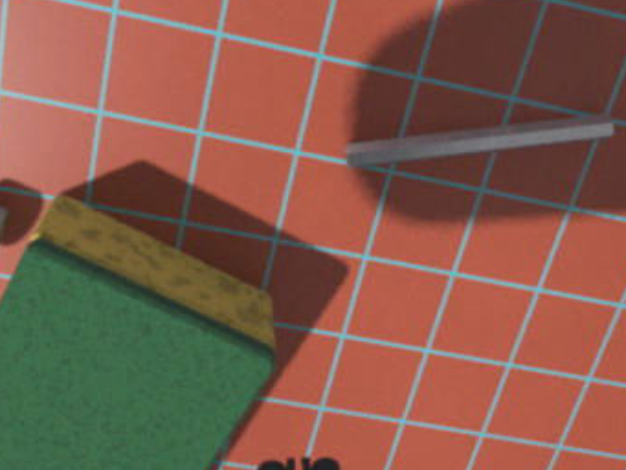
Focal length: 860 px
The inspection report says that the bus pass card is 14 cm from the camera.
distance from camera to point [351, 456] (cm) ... 23.6
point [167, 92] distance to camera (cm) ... 19.2
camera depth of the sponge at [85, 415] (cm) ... 18.7
